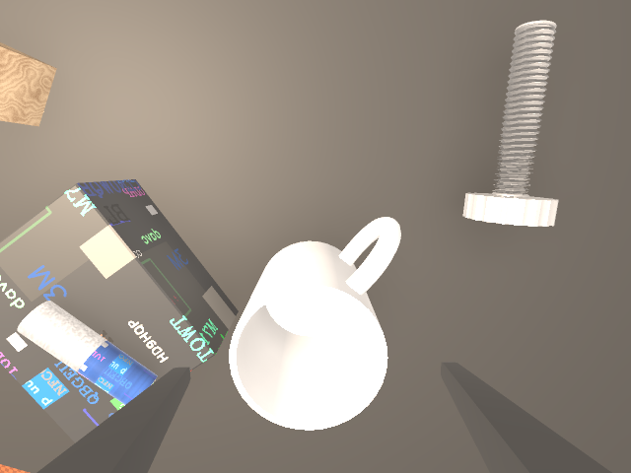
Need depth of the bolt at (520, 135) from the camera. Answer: 20.1 centimeters
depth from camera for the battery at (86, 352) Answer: 17.3 centimeters
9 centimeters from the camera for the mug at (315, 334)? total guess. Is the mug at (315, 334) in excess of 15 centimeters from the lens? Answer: yes
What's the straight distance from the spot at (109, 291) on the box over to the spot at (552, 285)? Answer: 27.2 centimeters
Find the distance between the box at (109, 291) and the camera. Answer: 18.5 centimeters
